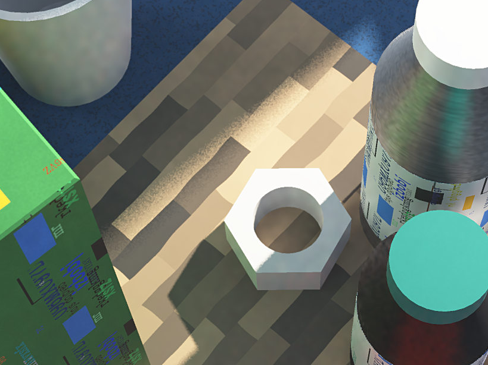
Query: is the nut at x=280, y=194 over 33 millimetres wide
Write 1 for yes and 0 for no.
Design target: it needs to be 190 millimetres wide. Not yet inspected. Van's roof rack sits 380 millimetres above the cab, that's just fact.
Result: 1
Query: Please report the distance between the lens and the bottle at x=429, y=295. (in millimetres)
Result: 396 millimetres
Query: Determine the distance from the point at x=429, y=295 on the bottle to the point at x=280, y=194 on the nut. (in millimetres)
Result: 121 millimetres
